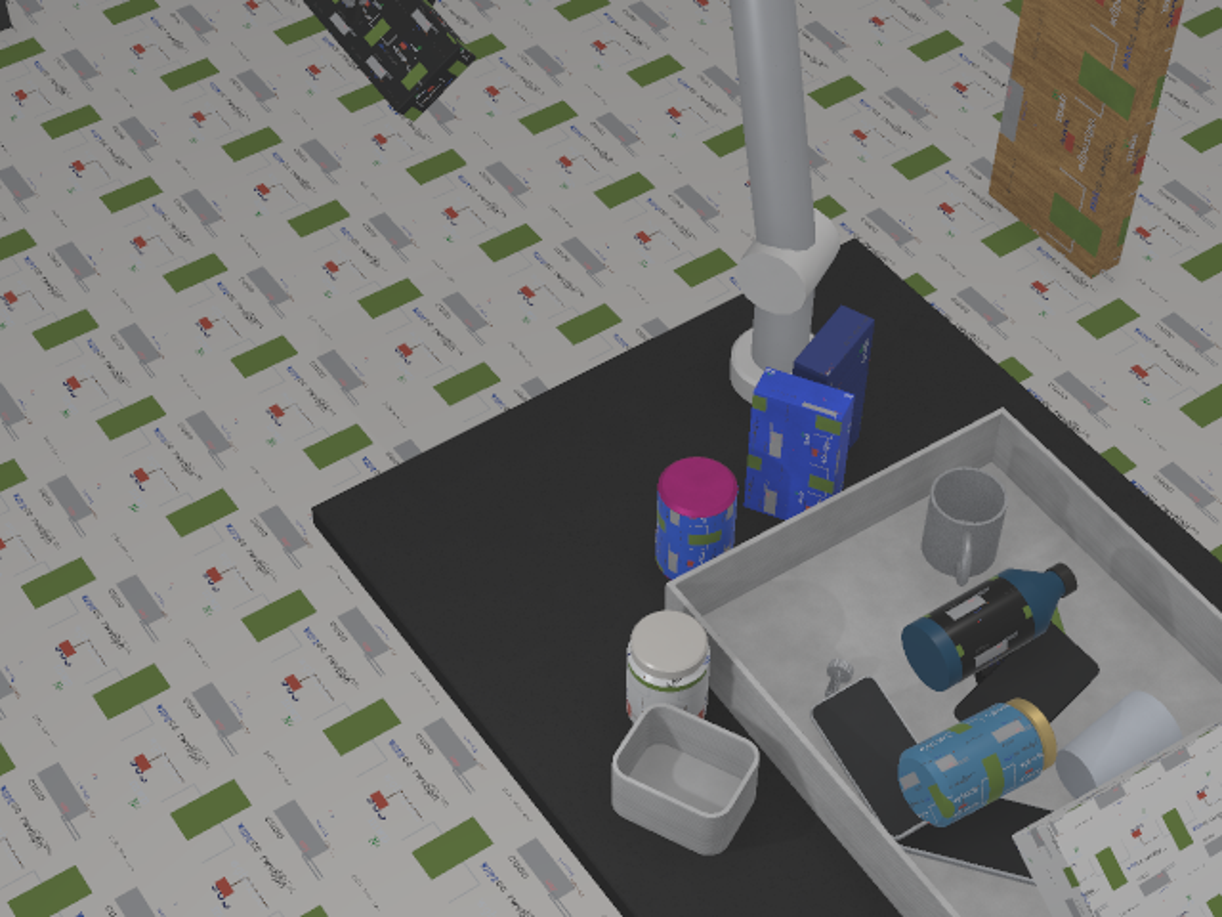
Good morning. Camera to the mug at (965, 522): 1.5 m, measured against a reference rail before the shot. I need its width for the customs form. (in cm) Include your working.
Distance from the camera = 150.0 cm, as given
Opposite edges: (927, 517), (999, 534)
Apparent span = sqrt((999 - 927)^2 + (534 - 517)^2) = 74 px
Focal length: about 2170 px
Physical span = distance from the camera * apparent span / focal length = 150.0 * 74 / 2170 = 5.1 cm
